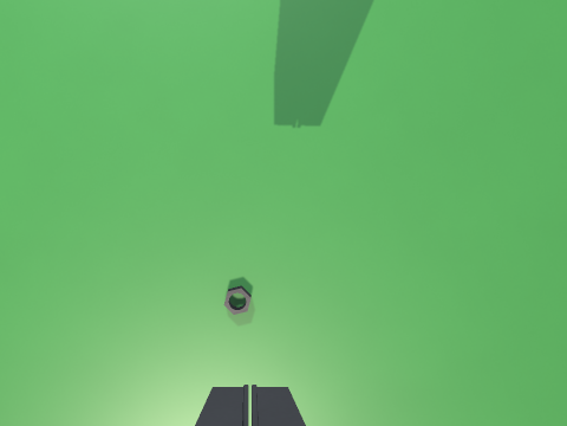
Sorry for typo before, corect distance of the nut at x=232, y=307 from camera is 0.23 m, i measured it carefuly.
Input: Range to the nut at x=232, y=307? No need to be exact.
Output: 0.23 m
